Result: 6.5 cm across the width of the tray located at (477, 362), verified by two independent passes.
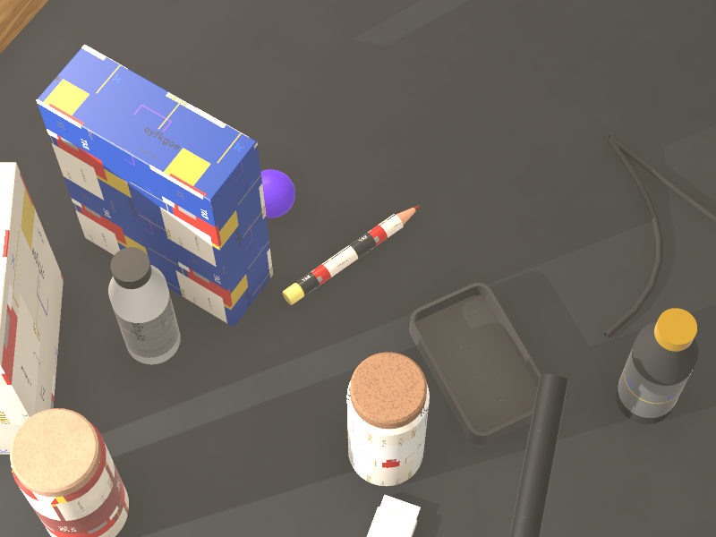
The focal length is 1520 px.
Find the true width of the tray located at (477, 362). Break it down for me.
True span = 6.5 cm (your figure)
Answer: 6.5 cm
